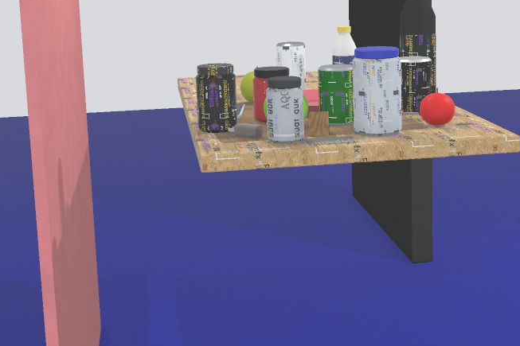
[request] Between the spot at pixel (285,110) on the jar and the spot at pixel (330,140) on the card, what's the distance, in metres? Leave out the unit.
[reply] 0.1
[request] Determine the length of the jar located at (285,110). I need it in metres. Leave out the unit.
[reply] 0.12
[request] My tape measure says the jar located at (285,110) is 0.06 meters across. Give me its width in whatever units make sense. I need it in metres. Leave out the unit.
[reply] 0.06
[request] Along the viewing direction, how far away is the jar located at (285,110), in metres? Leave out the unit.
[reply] 1.5
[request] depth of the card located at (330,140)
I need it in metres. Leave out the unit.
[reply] 1.53
